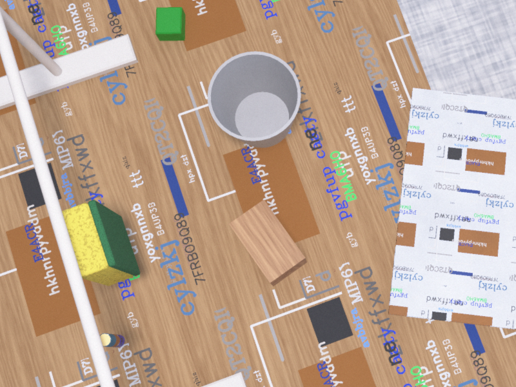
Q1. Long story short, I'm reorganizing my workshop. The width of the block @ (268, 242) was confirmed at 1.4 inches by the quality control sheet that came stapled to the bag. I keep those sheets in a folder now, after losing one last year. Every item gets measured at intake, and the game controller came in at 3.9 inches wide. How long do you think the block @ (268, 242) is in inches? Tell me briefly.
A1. It's 2.5 inches long.

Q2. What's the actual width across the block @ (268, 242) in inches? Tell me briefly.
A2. 1.4 inches wide.

